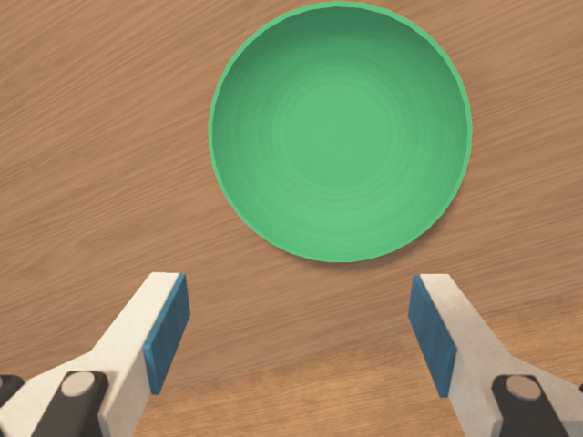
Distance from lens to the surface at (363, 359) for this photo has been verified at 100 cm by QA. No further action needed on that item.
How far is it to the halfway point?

Going by the figure you gave, it's 50 cm.

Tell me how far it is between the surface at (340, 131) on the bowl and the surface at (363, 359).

84.7 cm

